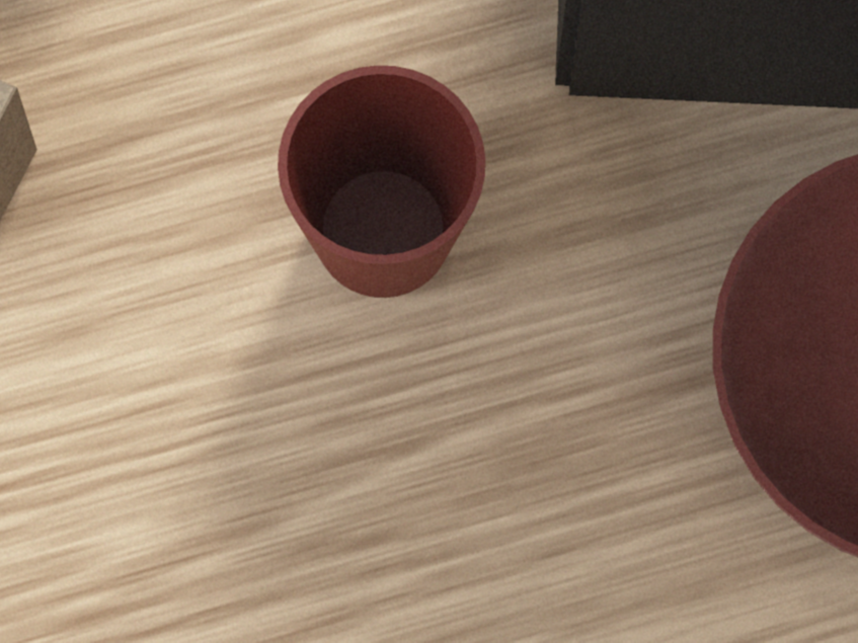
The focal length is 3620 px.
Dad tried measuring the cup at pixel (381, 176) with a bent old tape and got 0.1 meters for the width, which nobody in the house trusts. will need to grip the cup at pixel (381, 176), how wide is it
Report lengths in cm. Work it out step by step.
Depth ~ 116.2 cm
Opposite edges: (287, 123), (464, 226)
Size in pixels = sqrt((464 - 287)**2 + (226 - 123)**2) = 205 px
Actual size = depth * size in pixels / focal length = 116.2 * 205 / 3620 = 6.6 cm
